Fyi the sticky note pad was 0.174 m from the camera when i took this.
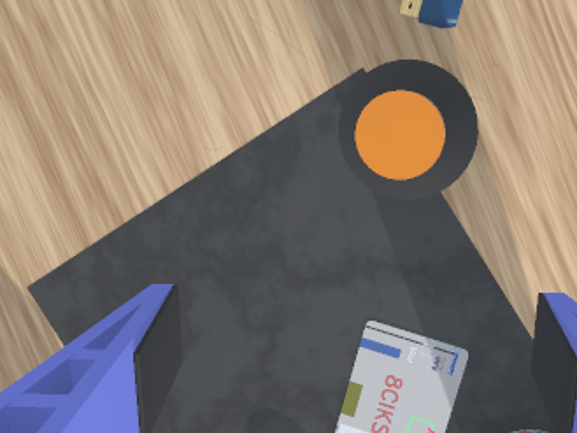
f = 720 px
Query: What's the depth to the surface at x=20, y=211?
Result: The surface at x=20, y=211 is at a depth of 0.405 m.
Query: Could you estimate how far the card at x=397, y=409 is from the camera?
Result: The card at x=397, y=409 sits 0.372 m from the camera.
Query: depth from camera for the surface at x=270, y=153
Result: The depth at the surface at x=270, y=153 is 0.366 m.
